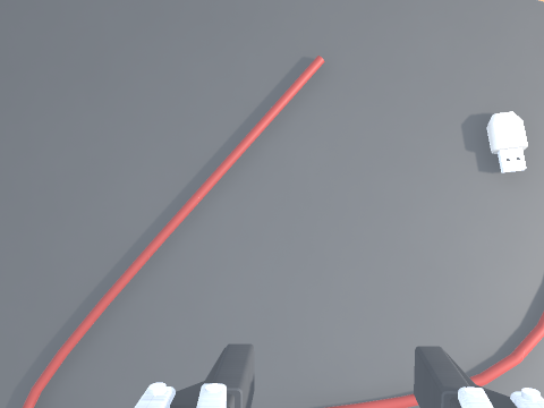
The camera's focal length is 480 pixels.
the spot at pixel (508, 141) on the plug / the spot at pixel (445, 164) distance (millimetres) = 35
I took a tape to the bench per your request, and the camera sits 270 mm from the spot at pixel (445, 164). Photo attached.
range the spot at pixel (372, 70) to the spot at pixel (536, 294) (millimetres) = 156
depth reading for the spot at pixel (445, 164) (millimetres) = 270
